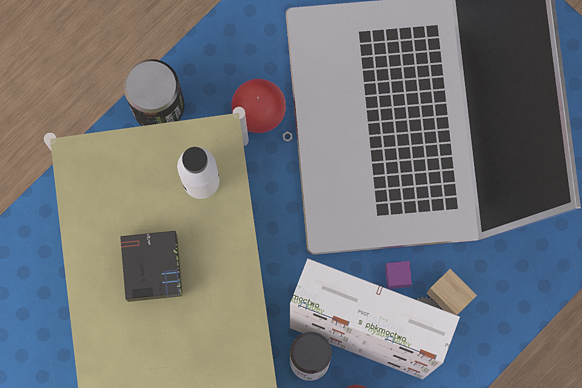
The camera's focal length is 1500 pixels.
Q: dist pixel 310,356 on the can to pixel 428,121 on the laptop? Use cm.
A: 39
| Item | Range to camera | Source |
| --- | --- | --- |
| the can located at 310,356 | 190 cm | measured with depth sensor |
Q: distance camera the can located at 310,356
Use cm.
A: 190
